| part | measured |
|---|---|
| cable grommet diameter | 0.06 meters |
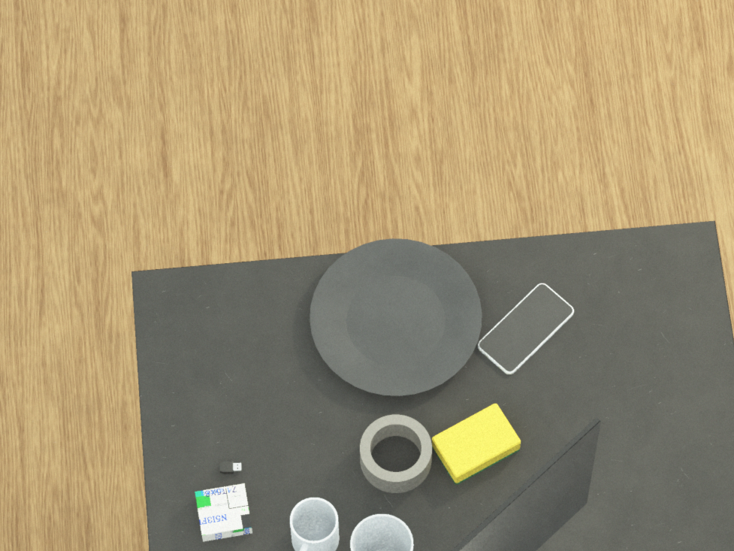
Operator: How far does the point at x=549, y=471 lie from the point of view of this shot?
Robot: 3.83 meters.
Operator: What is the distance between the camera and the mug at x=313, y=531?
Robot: 4.23 meters.
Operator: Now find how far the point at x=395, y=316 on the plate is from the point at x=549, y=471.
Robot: 0.62 meters.
